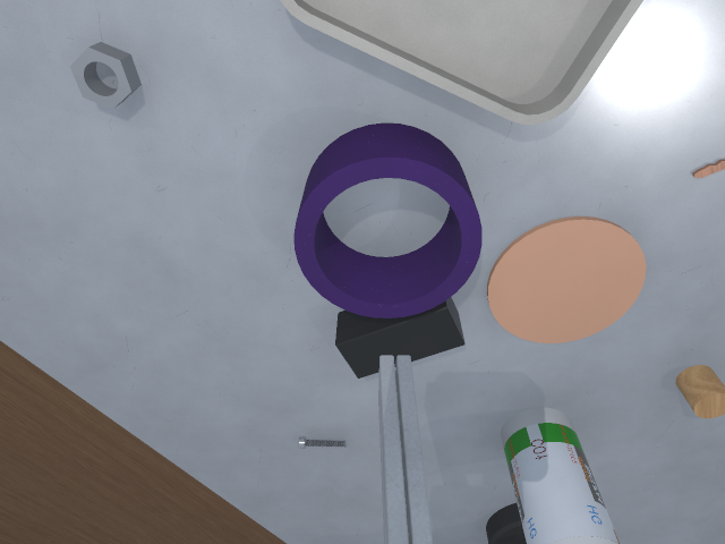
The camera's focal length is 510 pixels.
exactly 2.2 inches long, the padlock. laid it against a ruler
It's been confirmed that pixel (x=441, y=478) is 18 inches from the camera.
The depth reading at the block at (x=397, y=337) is 12.4 inches.
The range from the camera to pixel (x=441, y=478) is 18 inches.
